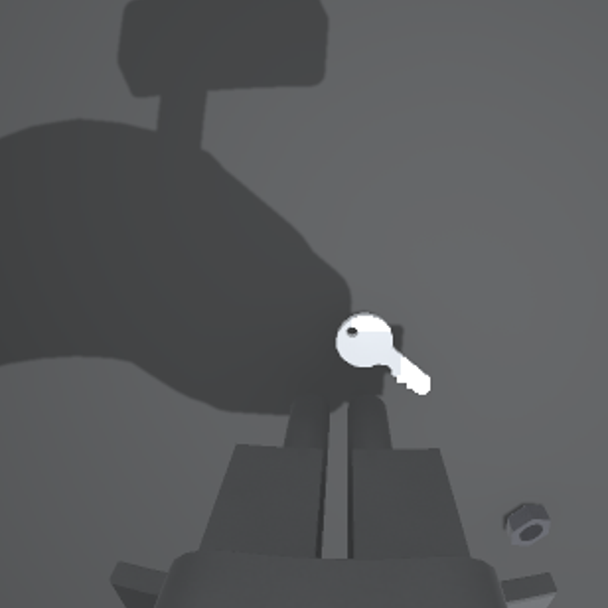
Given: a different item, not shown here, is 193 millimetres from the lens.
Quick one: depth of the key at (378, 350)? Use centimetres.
about 14 cm
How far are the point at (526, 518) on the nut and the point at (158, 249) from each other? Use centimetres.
about 19.4 cm
